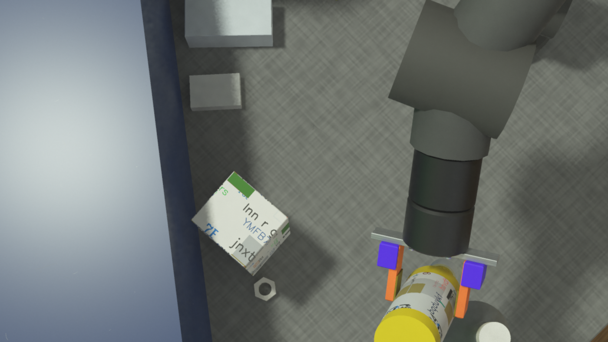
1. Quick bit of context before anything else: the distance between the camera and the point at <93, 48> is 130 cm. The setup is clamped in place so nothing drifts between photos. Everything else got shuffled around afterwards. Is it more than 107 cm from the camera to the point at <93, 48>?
Yes
